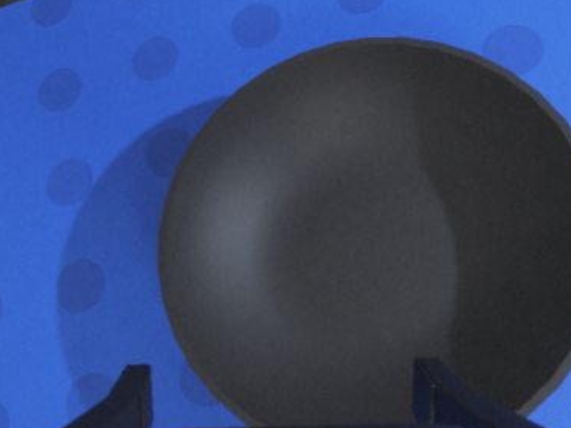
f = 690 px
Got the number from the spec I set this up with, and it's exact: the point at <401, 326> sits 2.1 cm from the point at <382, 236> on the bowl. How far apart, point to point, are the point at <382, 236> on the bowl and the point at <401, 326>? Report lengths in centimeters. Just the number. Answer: 2.1
